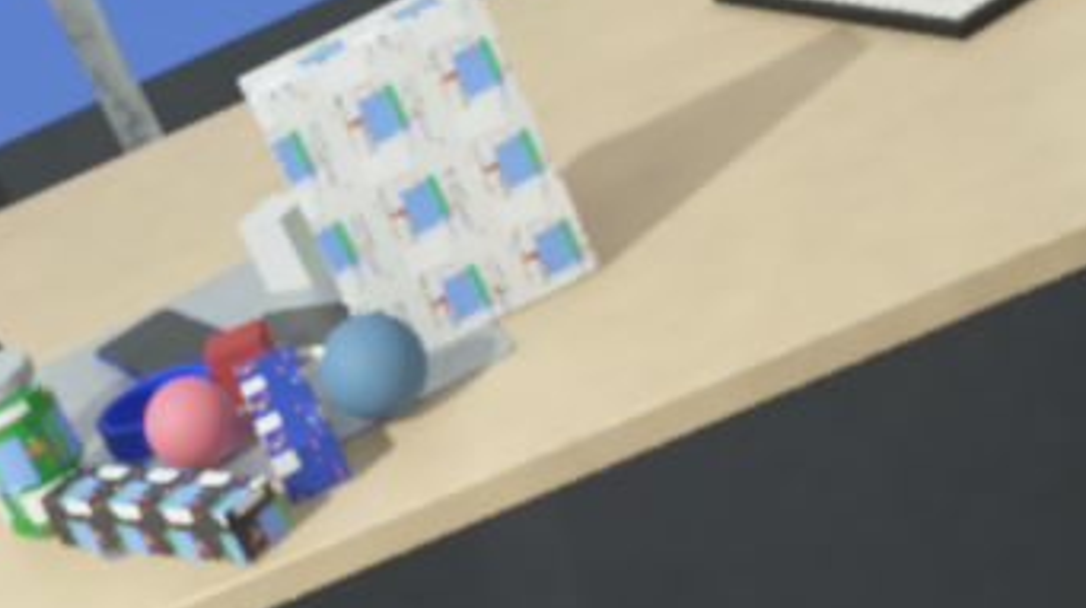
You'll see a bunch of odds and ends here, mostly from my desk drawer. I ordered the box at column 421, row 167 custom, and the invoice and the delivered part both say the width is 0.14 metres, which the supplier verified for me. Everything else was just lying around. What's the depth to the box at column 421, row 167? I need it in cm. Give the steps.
True size ≈ 14.0 cm (given)
Edges: (309, 226), (533, 118)
Apparent size = √((533 − 309)² + (226 − 118)²) = 249 px
Focal length ≈ 2790 px
Distance = focal length × true size ÷ apparent size = 2790 × 14.0 ÷ 249 = 156.9 cm
